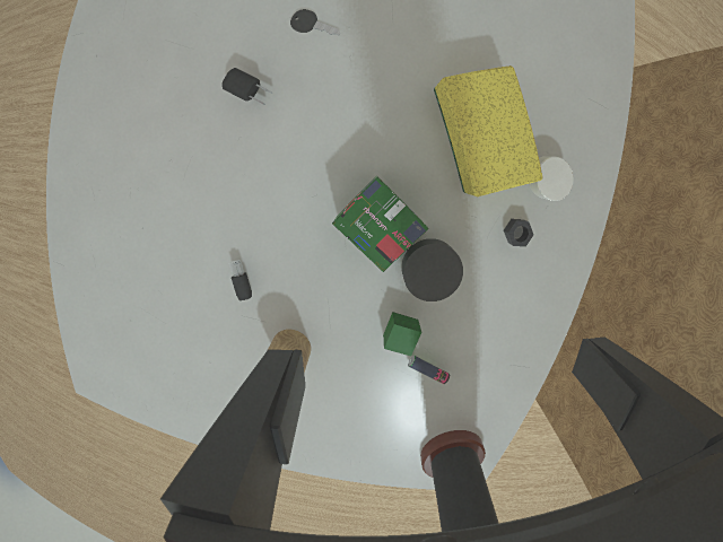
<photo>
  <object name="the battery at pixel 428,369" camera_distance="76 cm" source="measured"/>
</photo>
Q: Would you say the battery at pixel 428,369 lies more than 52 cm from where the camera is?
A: yep
